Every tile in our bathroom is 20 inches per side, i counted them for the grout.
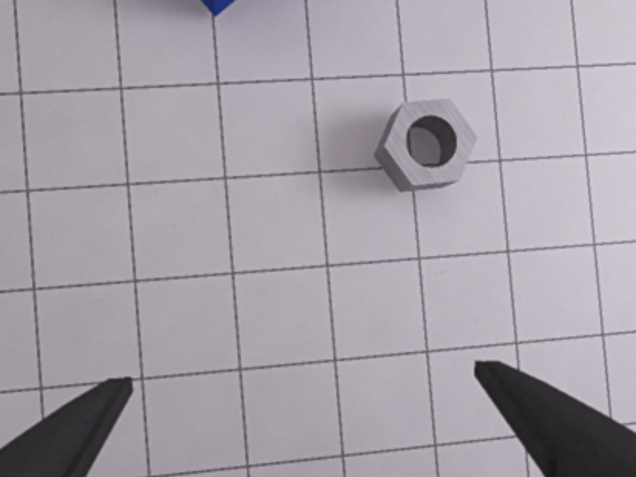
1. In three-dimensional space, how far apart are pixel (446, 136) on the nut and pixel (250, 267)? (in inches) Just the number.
4.5
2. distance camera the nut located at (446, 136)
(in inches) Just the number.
10.3
